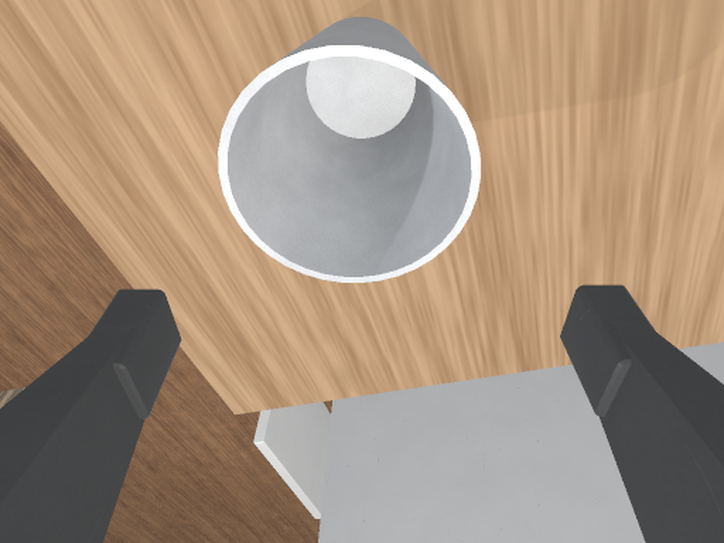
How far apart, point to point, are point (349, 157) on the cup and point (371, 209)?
about 0.043 metres
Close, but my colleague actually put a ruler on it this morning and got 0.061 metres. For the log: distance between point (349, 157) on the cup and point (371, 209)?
0.061 metres
